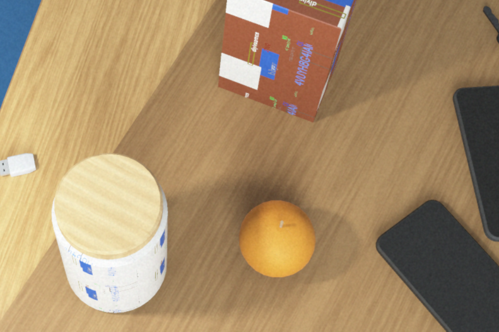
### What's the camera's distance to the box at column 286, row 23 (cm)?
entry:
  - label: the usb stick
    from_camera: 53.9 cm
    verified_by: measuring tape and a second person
80.3 cm

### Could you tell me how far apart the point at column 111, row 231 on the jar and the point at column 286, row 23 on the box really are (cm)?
22.3 cm

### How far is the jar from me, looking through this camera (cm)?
71.9 cm

